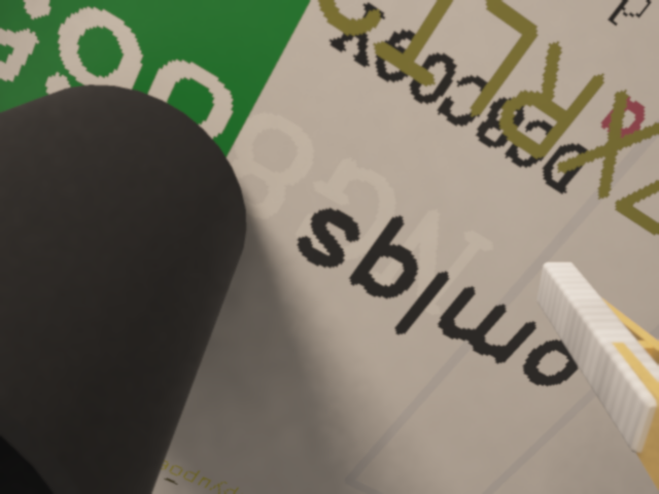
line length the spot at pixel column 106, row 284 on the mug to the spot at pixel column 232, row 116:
7.8 cm.
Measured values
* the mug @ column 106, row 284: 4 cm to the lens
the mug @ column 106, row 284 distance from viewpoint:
4 cm.
